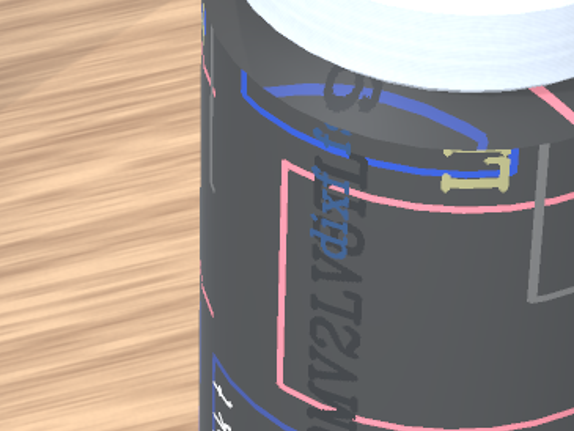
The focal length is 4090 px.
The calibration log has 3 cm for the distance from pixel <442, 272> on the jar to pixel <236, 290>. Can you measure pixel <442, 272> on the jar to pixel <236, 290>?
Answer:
3 cm.
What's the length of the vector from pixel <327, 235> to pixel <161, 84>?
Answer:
18.2 cm.
